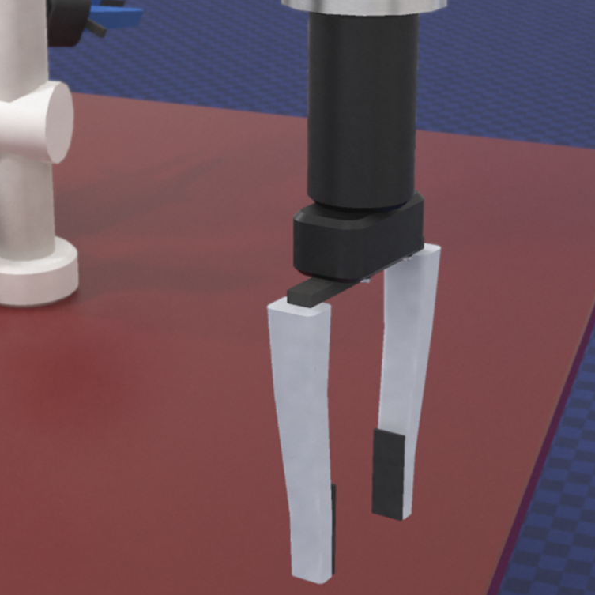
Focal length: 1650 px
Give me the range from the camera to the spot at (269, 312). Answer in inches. 24.7 inches.
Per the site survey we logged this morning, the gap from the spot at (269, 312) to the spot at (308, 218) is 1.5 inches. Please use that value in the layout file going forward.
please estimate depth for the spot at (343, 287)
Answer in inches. 24.3 inches.
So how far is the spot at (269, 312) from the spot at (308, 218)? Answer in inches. 1.5 inches.
